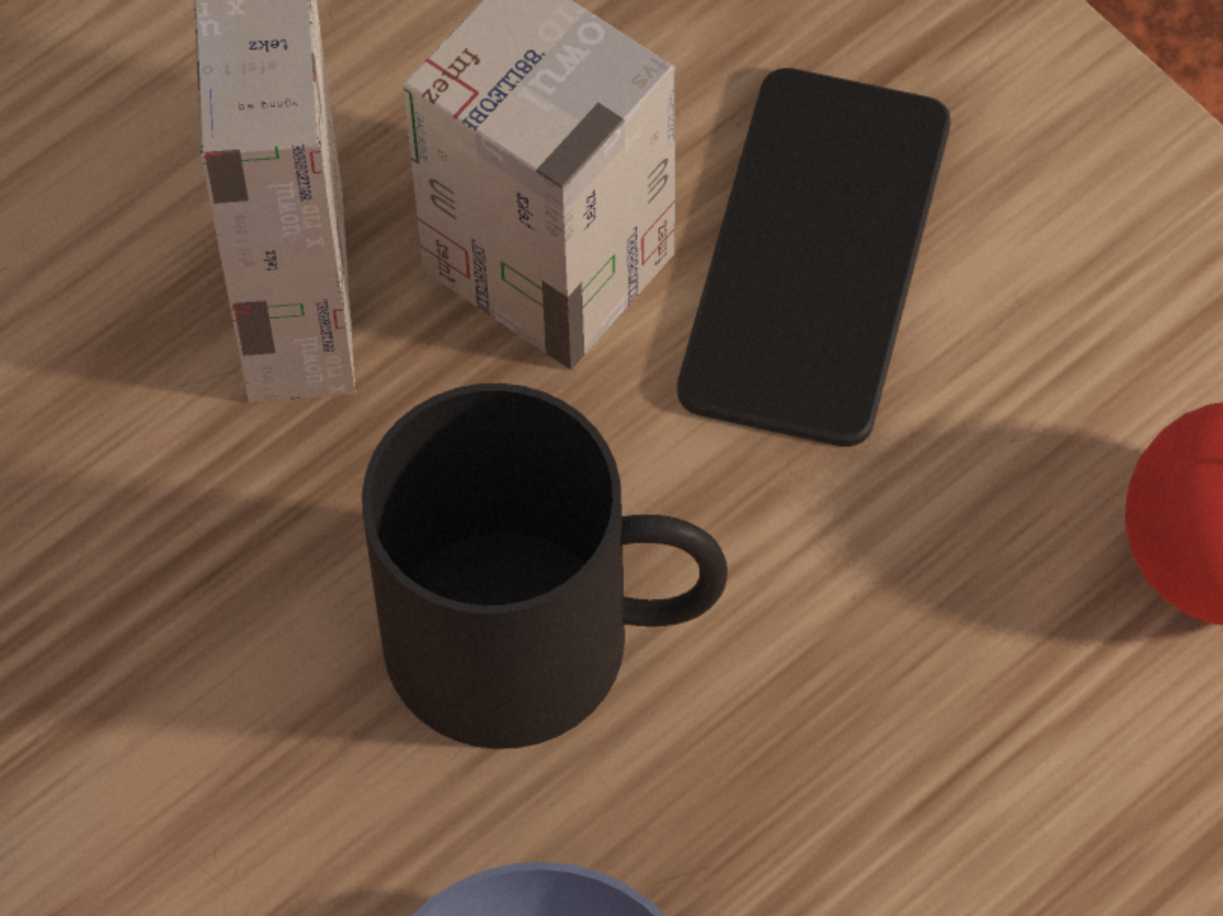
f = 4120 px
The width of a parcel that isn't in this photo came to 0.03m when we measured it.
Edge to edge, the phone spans 0.07m.
